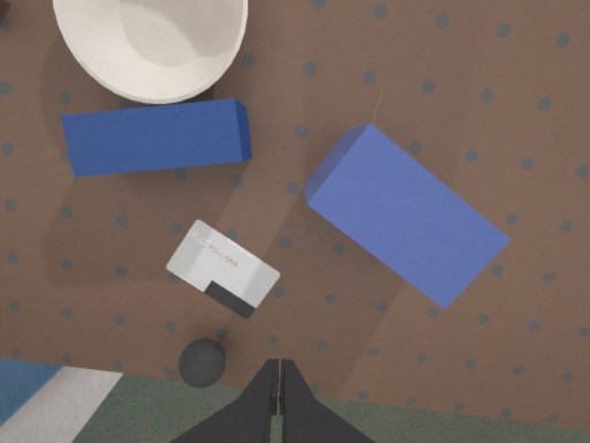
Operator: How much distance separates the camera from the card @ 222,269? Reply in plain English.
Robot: The camera is separated from the card @ 222,269 by 11.8 inches.
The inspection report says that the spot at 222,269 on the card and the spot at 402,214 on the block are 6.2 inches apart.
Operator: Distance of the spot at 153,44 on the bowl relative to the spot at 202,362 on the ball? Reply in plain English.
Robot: Taking depth into account, the spot at 202,362 on the ball and the spot at 153,44 on the bowl are 9.3 inches apart.
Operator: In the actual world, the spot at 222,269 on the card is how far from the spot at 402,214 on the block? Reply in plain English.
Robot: The Euclidean distance from the spot at 222,269 on the card to the spot at 402,214 on the block measures 6.2 inches.
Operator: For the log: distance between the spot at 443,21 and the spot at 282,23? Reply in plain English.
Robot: As the crow flies, the spot at 443,21 to the spot at 282,23 is 4.4 inches.
